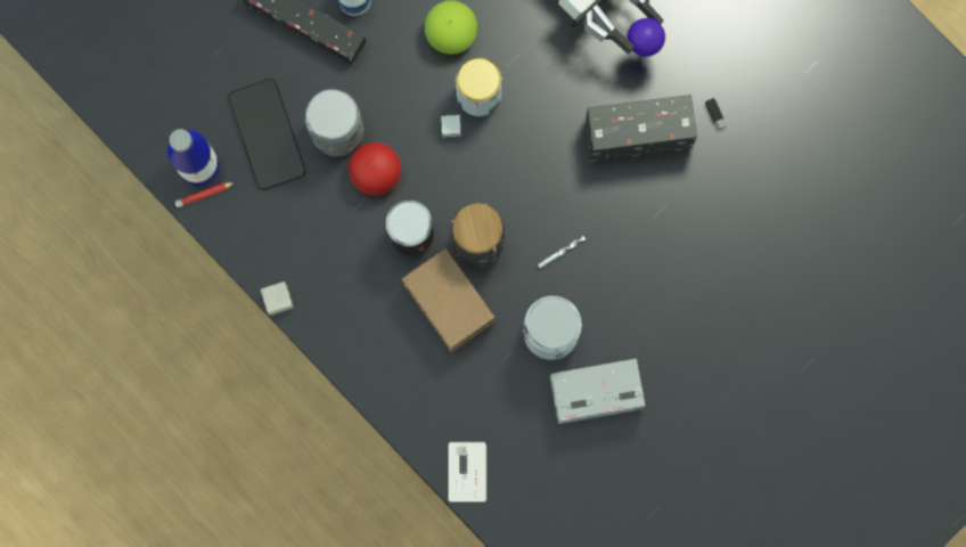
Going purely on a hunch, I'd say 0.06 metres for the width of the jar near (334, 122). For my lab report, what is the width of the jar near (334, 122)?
0.08 metres.
